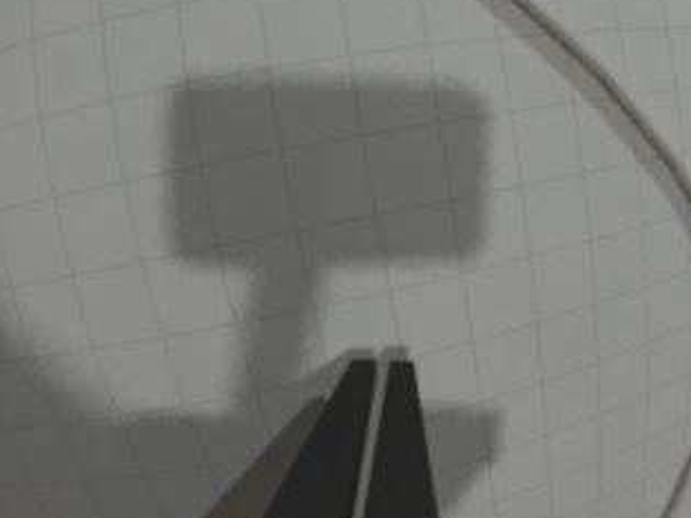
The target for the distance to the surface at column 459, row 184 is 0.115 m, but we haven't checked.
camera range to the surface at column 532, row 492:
0.132 m
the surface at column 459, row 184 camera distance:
0.11 m
